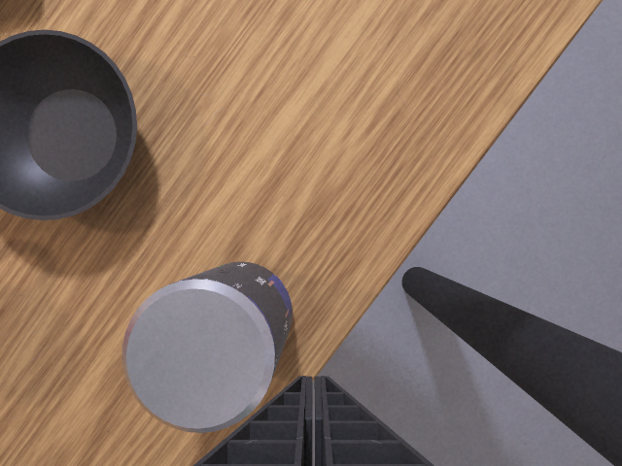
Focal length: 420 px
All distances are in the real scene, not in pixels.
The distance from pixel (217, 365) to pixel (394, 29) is 254 millimeters.
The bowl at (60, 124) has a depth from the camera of 306 millimeters.
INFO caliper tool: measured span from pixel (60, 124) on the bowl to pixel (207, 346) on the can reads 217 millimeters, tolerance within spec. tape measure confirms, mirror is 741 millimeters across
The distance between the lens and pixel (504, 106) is 298 millimeters.
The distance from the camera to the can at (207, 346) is 197 millimeters.
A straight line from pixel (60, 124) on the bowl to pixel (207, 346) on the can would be 217 millimeters long.
